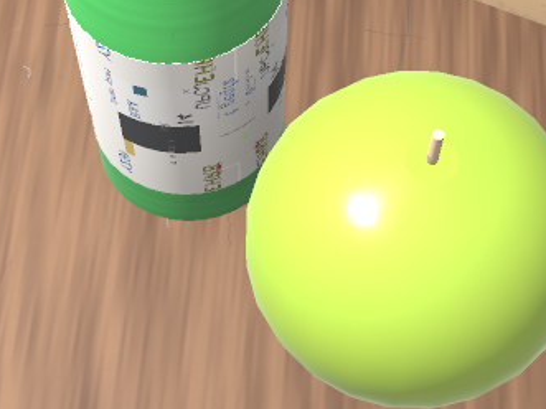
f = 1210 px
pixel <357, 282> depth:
25.5 cm
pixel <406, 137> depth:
26.1 cm
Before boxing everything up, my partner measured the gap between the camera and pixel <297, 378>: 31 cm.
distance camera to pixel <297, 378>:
31 cm
